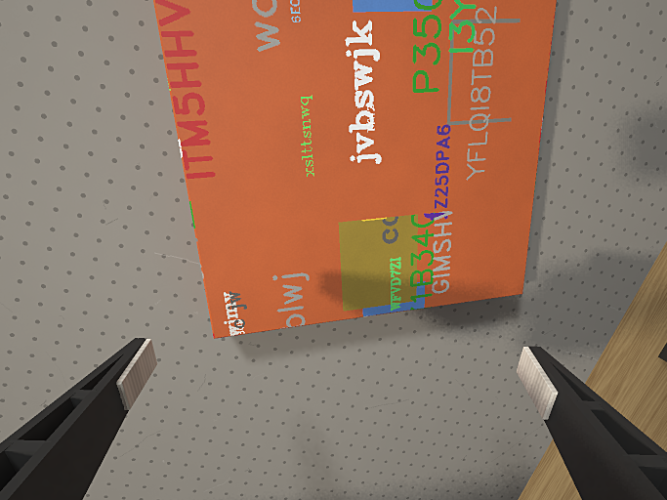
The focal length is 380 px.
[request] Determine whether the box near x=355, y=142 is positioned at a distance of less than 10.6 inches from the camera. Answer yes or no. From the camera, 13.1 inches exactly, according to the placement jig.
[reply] no
